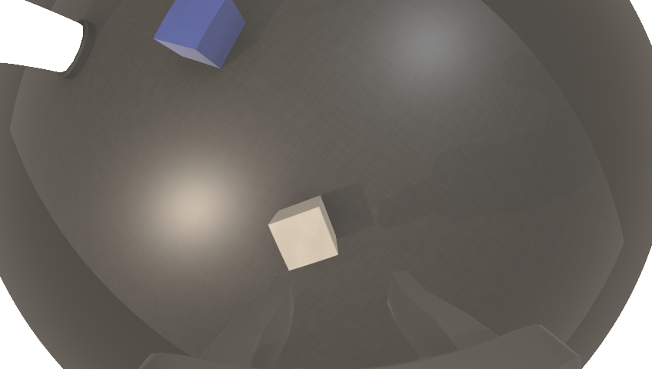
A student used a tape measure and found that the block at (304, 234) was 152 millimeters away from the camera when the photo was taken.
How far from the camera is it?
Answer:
152 millimeters
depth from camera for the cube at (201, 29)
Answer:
126 millimeters
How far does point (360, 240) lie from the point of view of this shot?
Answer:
193 millimeters
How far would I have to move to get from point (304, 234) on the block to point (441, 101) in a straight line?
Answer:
151 millimeters
